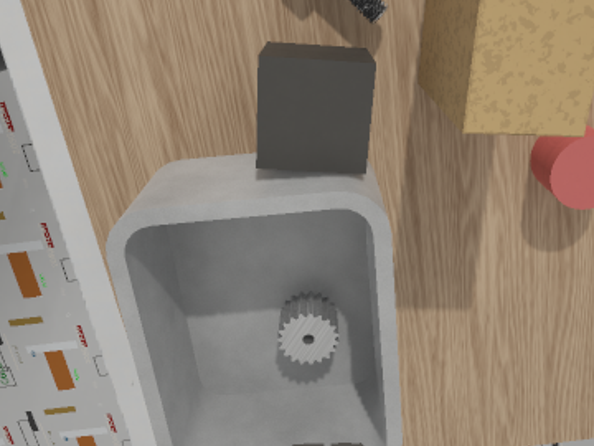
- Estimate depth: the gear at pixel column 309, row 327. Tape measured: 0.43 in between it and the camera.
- That 0.43 in doesn't fit this picture. I'd estimate 12.3 in.
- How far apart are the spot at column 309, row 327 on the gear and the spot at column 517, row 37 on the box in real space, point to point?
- 7.5 in
